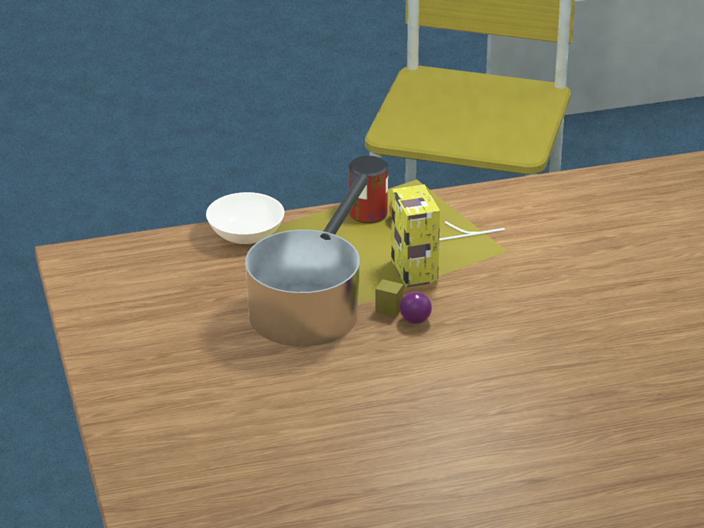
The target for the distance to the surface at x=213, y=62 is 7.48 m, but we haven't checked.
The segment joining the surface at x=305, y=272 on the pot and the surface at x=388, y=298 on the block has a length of 0.18 m.
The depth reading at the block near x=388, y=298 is 3.58 m.
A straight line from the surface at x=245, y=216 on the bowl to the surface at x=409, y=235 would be 0.39 m long.
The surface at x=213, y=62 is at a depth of 6.16 m.
